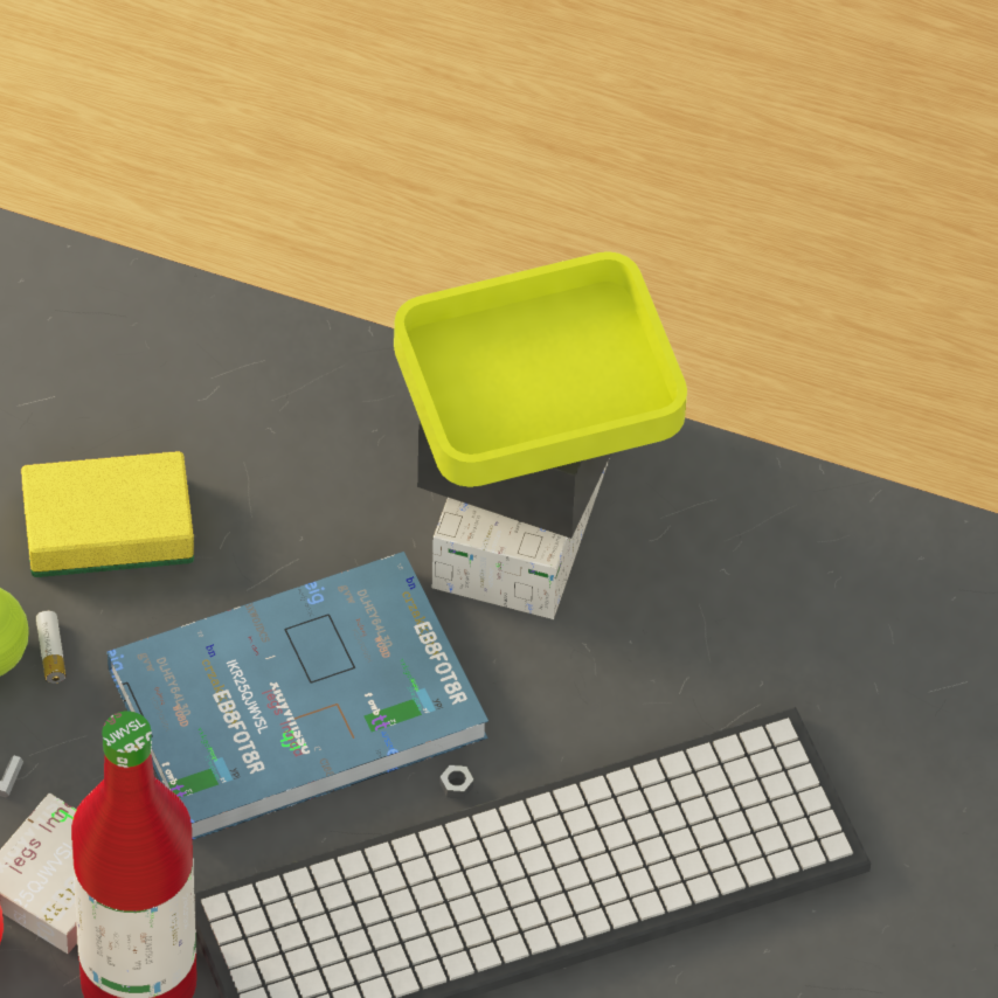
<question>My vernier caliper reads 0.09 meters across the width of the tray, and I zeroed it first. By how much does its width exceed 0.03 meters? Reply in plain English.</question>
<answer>Going by the figure you gave, it's 0.06 meters.</answer>
